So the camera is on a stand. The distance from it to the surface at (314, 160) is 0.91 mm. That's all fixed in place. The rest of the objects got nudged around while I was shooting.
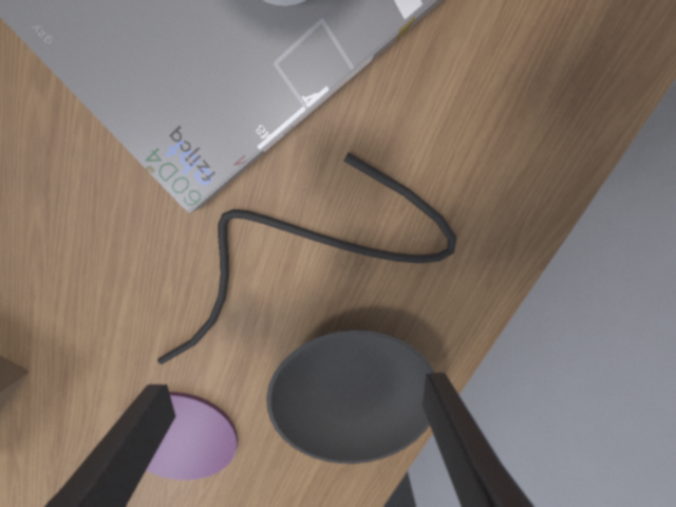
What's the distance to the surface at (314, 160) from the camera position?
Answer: It looks closer to 162 mm, so I'd double-check that 0.91 mm.
